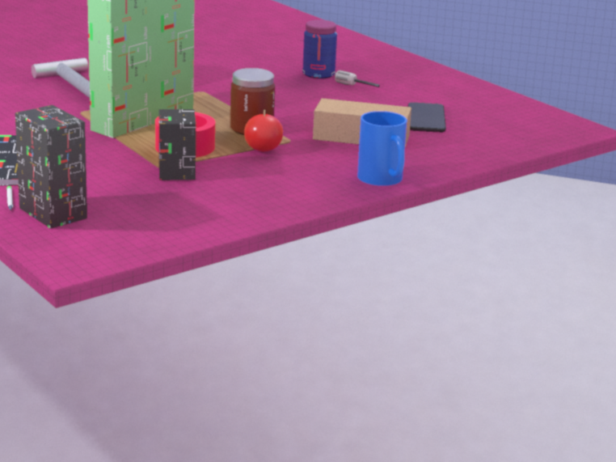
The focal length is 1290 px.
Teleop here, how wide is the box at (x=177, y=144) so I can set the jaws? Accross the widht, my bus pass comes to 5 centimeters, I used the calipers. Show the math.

Depth ~ 207.8 cm
Edges: (158, 144), (195, 144)
Apparent size = 195 - 158 = 37 px
True size = depth * apparent size / focal length = 207.8 * 37 / 1290 = 6.0 cm
